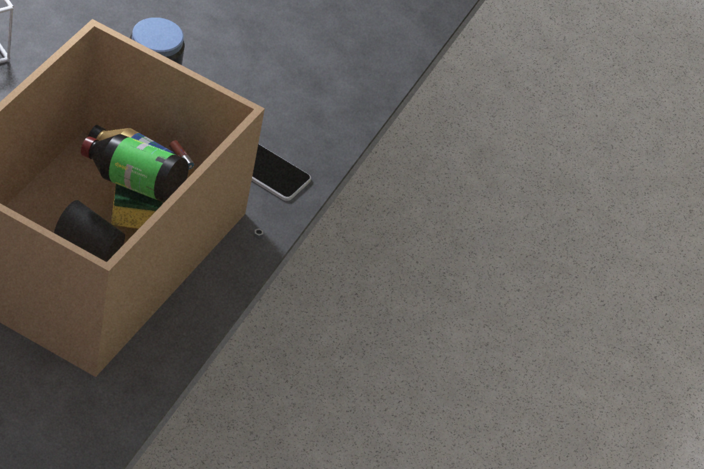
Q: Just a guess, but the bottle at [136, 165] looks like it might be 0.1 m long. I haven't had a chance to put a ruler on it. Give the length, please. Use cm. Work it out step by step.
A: Distance from the camera ≈ 313.7 cm
Edges: (82, 144), (181, 183)
Size in pixels = √((181 - 82)² + (183 - 144)²) = 106 px
Focal length ≈ 2190 px
True size = distance from the camera · size in pixels / focal length = 313.7 · 106 / 2190 = 15.2 cm
